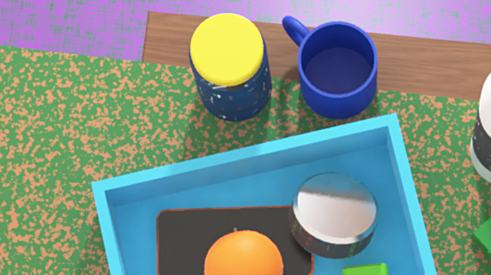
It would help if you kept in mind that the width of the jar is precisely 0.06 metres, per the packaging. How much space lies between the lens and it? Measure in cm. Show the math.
True size = 6.0 cm (given)
Opposite edges: (193, 75), (268, 60)
Size in pixels = sqrt((268 - 193)^2 + (75 - 60)^2) = 76 px
Focal length ≈ 1950 px
Distance = focal length * true size / size in pixels = 1950 * 6.0 / 76 = 153.9 cm
